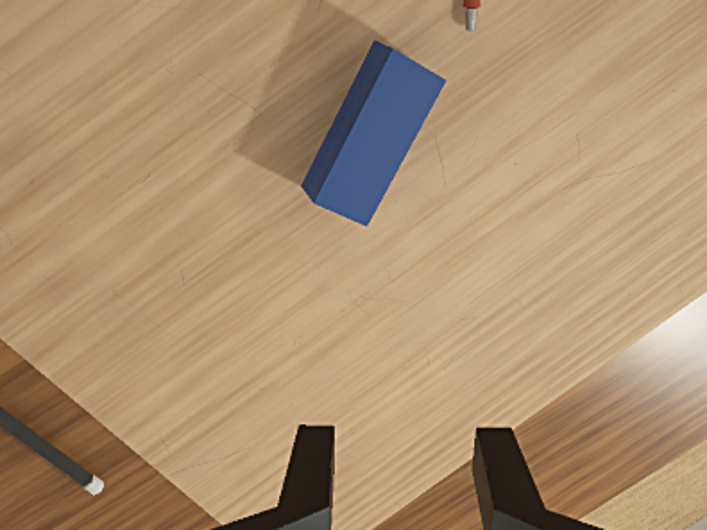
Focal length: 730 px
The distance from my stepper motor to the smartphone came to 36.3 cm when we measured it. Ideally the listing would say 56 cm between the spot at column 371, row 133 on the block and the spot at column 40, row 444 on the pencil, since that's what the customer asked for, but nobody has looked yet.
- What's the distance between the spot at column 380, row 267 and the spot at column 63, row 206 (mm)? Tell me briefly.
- Roughly 171 mm.
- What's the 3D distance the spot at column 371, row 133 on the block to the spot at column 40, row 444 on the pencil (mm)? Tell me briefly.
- Straight line: 244 mm.
